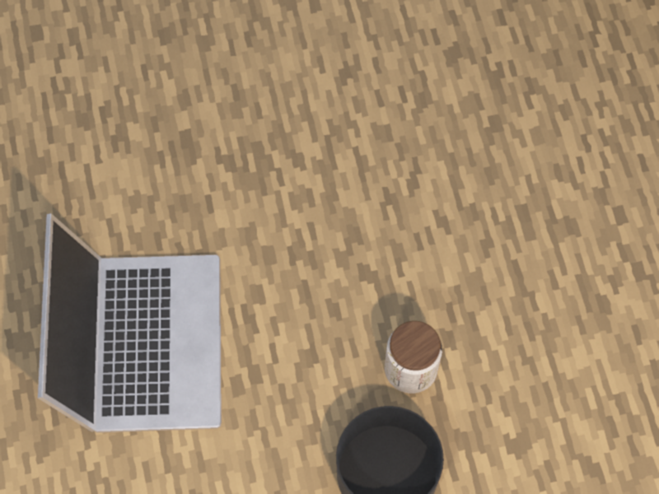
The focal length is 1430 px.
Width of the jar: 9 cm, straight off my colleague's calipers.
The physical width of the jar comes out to 9 cm.
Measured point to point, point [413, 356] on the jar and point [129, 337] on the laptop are 51 cm apart.
